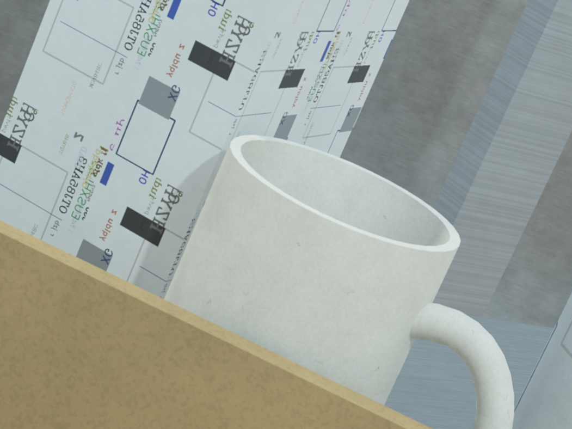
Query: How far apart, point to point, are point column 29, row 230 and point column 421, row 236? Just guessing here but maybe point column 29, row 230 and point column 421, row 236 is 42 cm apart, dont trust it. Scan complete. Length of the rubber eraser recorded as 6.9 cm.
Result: ~11.7 cm
